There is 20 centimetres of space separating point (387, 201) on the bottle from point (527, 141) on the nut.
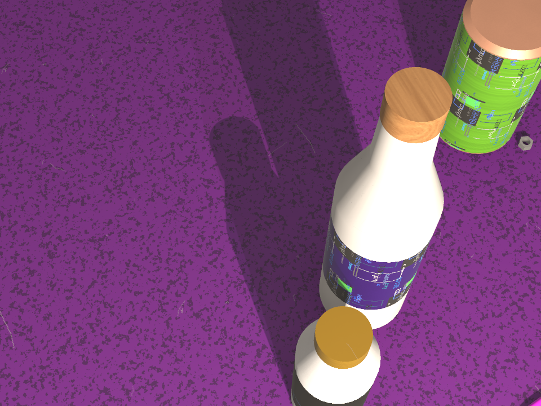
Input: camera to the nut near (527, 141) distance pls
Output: 46.5 centimetres
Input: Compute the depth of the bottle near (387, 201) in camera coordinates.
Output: 30.1 centimetres
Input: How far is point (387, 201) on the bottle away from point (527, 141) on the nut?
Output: 20 centimetres
